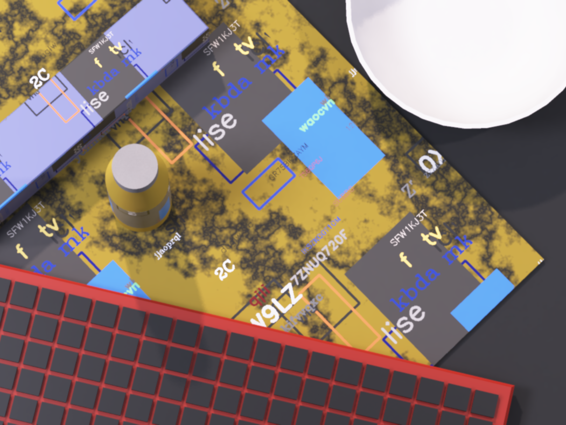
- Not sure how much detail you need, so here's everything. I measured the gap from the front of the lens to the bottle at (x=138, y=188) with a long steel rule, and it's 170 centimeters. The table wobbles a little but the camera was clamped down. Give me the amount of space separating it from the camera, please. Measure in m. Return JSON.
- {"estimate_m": 1.7}
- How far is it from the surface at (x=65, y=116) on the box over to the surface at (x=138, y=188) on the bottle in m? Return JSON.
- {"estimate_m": 0.12}
